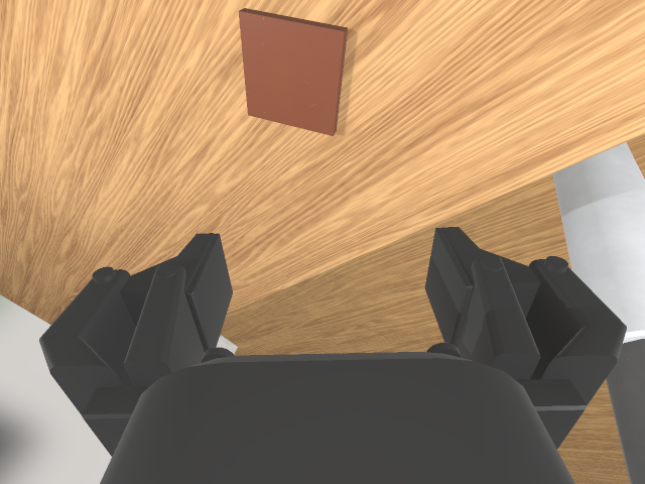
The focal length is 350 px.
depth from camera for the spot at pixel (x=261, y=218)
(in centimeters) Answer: 36
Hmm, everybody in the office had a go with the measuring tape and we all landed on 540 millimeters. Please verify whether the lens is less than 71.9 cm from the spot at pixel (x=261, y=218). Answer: Yes.
